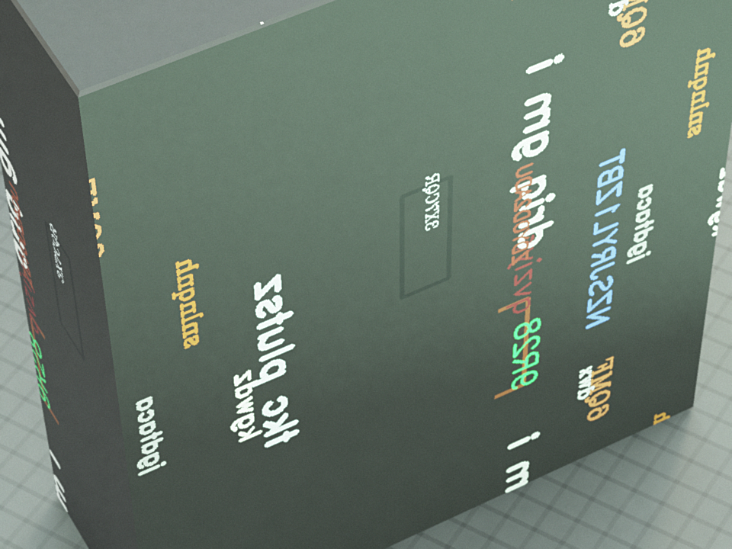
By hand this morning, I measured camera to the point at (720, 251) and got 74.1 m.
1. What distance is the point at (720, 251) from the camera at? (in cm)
I think there's been a mix-up: it looks like 74.1 cm, not 74.1 m.
